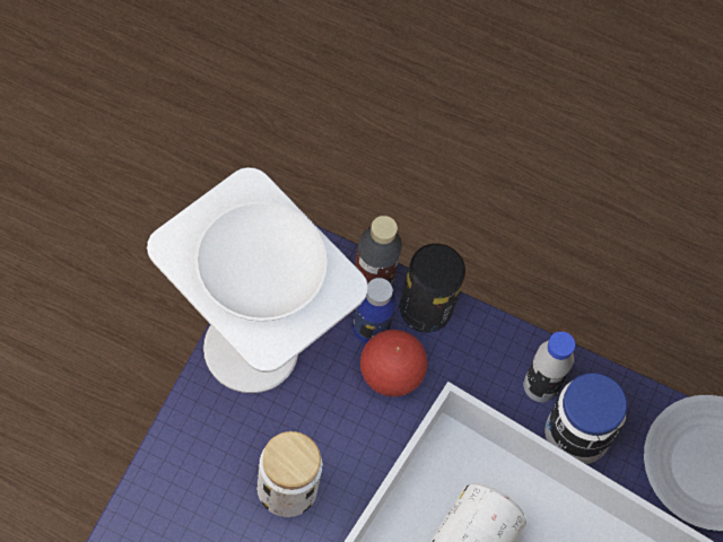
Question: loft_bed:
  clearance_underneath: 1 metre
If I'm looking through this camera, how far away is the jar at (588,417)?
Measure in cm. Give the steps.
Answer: Actual size ≈ 7.8 cm
Edge pixels: (558, 397), (617, 433)
Apparent size = √((617 - 558)² + (433 - 397)²) = 69 px
Focal length ≈ 1740 px
Distance = focal length × actual size / apparent size = 1740 × 7.8 / 69 = 196.7 cm
